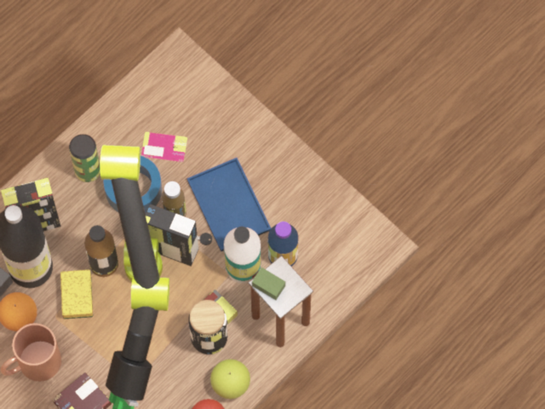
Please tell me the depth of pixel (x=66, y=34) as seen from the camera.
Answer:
5.49 m
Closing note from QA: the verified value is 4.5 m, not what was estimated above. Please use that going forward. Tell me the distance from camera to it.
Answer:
4.5 m
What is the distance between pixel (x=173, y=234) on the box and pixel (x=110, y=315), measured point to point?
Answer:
0.19 m
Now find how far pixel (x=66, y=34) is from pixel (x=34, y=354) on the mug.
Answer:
1.14 m
